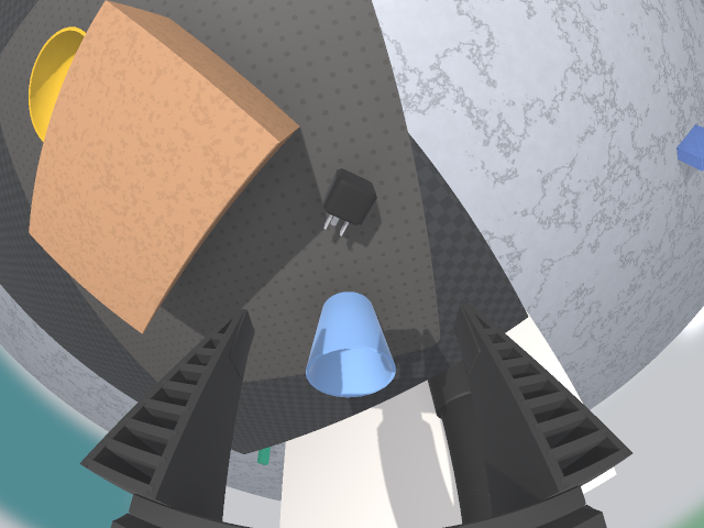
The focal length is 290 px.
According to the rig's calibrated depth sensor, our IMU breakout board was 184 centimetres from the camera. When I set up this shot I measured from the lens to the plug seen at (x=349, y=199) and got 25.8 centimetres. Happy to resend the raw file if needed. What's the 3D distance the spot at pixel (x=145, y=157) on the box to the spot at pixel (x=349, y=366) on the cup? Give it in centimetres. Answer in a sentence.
Going straight from the spot at pixel (x=145, y=157) on the box to the spot at pixel (x=349, y=366) on the cup covers 32.5 centimetres.

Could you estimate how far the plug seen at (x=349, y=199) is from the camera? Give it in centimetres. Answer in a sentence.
The camera sees the plug seen at (x=349, y=199) at a depth of 25.8 centimetres.

